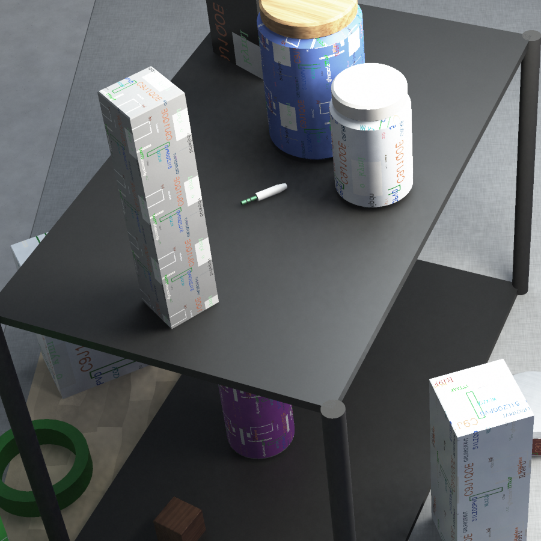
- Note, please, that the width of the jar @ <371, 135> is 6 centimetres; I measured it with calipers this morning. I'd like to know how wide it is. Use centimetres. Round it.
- 6 centimetres
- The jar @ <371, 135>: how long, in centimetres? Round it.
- 11 centimetres
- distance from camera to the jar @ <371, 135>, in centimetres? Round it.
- 104 centimetres
